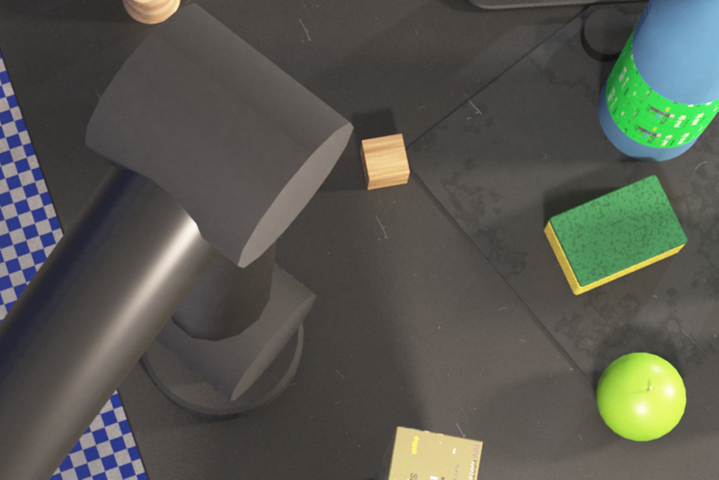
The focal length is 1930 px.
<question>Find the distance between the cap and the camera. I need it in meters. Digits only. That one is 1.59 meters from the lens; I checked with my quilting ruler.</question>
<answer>1.59</answer>
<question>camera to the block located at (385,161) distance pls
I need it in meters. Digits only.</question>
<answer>1.55</answer>
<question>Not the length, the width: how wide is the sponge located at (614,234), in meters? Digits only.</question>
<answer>0.06</answer>
